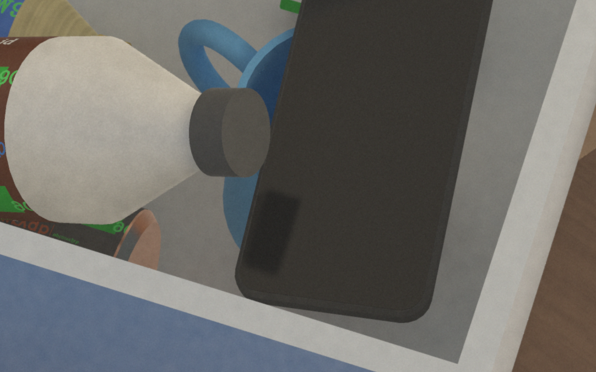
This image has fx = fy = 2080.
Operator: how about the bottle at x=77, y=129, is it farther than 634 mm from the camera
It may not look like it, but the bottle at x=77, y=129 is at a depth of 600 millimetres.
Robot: Nope
